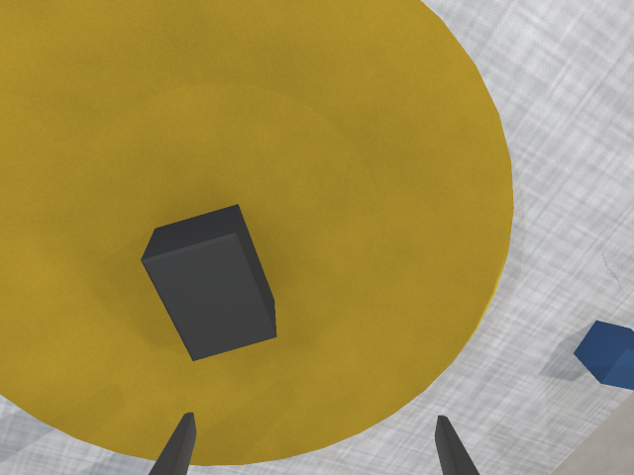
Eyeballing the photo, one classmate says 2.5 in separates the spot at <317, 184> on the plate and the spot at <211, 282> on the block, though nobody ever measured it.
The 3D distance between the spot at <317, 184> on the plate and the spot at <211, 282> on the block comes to 1.9 in.
